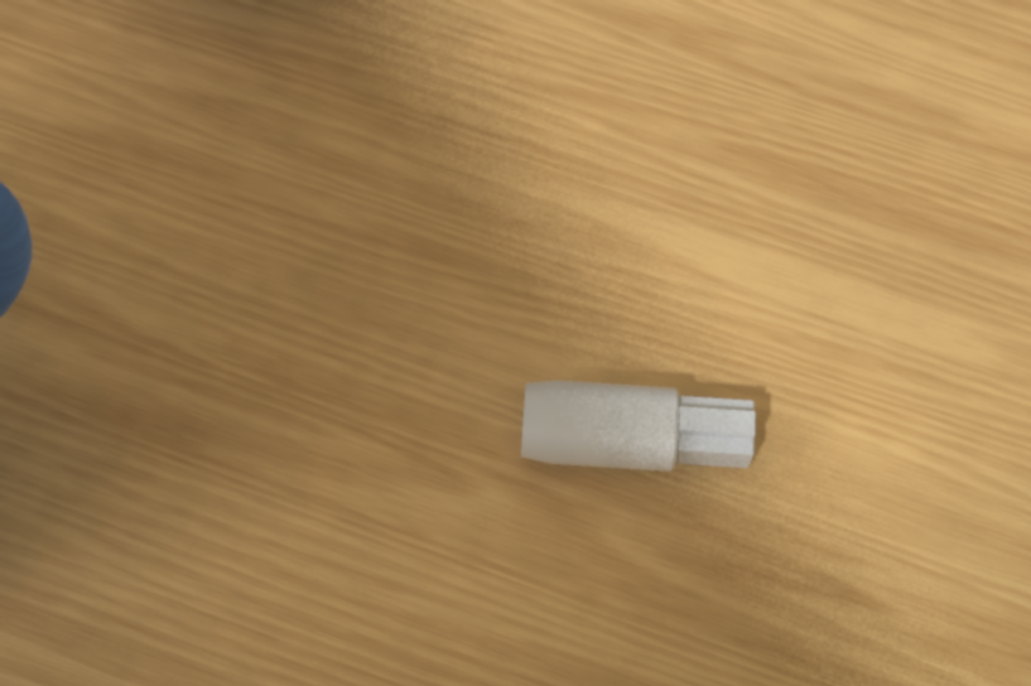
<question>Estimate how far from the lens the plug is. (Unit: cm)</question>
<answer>Depth: 32.1 centimetres.</answer>
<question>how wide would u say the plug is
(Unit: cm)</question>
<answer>Somewhere near 1.6 centimetres.</answer>
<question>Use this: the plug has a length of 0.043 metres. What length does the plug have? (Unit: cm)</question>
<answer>It's 4.3 centimetres long.</answer>
